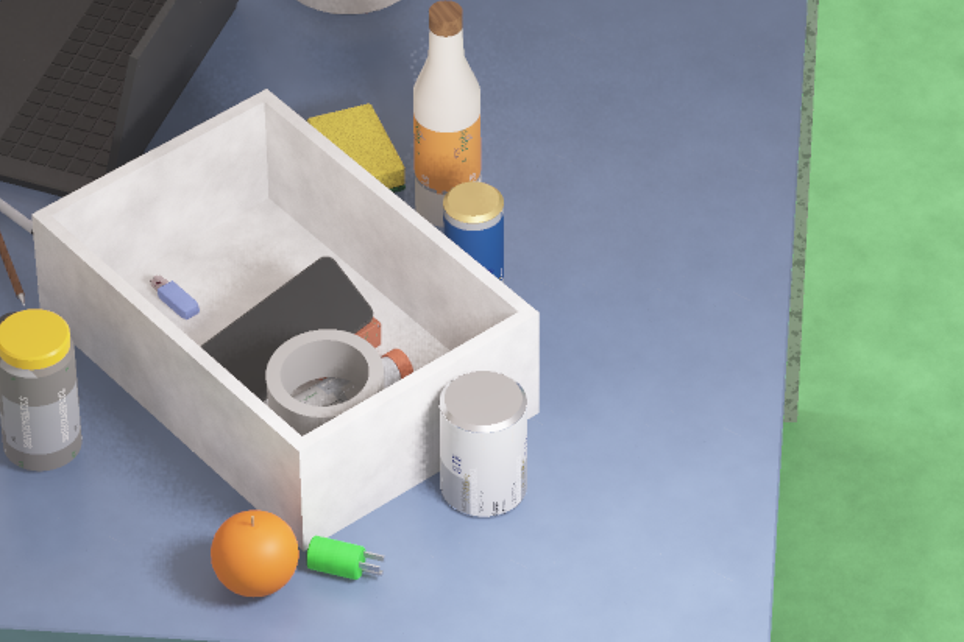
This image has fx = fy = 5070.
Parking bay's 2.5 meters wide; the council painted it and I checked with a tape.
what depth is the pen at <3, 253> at 4.56 meters, roughly.
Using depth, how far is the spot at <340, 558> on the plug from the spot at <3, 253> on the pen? It's about 0.5 meters.
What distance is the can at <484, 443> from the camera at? Estimated at 4.25 meters.
